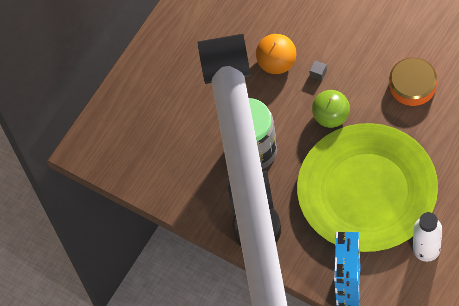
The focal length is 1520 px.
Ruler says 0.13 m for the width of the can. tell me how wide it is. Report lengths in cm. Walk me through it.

Actual span ≈ 13.0 cm (your figure)
No estimate is needed, so the answer is 13.0 cm.
